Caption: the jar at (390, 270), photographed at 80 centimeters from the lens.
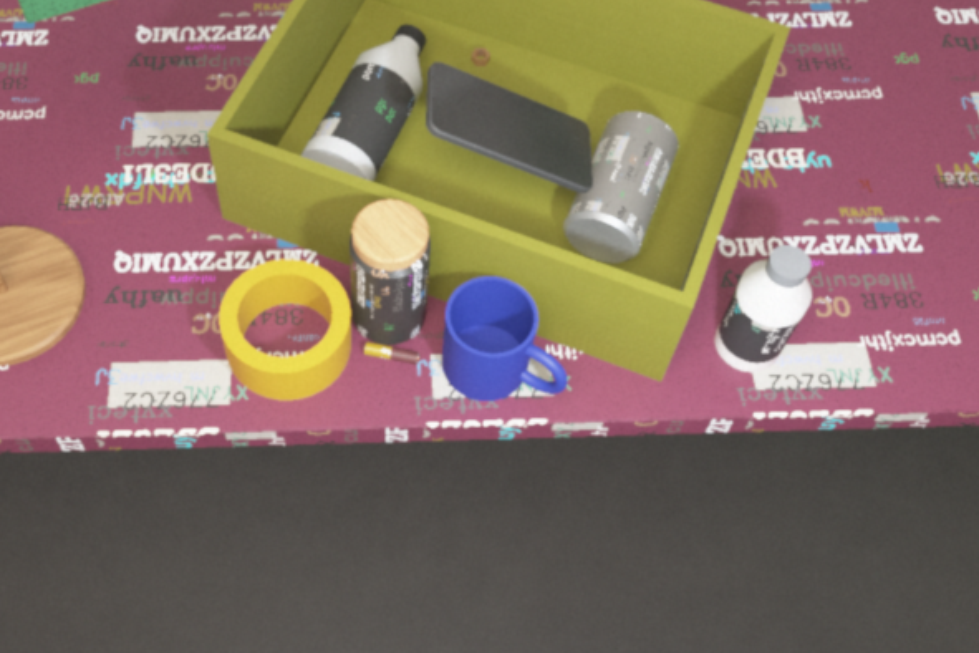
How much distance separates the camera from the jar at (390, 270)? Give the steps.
Depth = 80.0 cm (from the question)
There's nothing to calculate: the depth is 80.0 cm.
